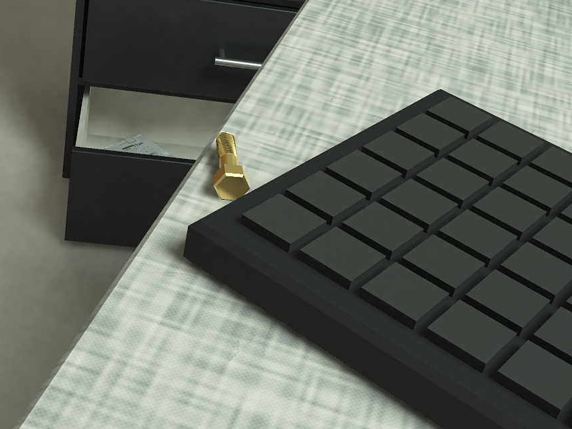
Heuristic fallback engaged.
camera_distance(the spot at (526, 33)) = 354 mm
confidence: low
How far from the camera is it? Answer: approx. 450 mm
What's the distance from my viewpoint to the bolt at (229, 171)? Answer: approx. 297 mm
